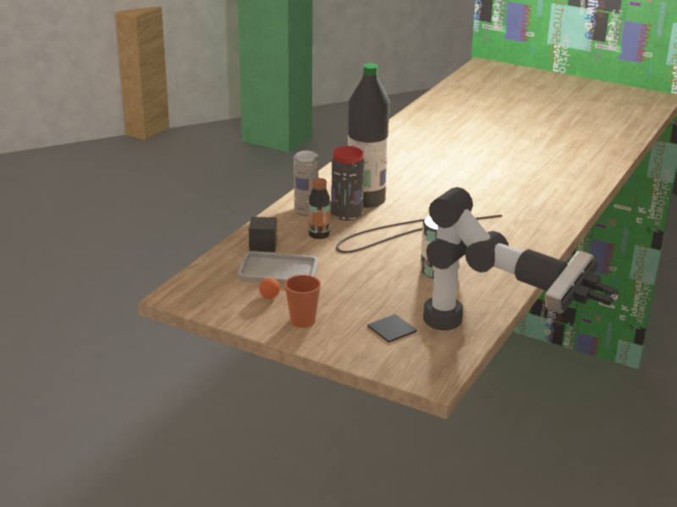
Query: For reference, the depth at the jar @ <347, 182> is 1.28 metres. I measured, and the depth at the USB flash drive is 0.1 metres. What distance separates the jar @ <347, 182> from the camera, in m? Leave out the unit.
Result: 1.28
